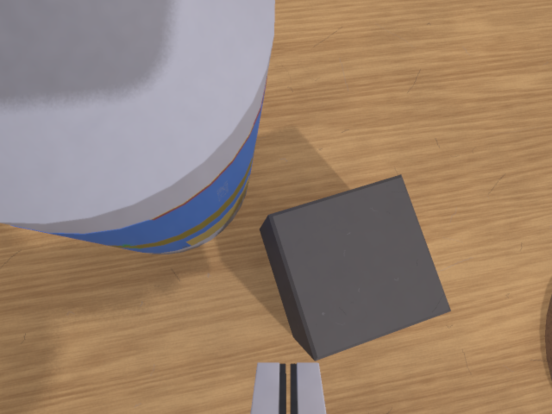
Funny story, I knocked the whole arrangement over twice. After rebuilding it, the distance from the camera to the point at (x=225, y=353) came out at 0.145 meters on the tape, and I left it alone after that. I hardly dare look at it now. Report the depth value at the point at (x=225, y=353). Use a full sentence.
The distance from the camera to the point at (x=225, y=353) is 0.145 meters.

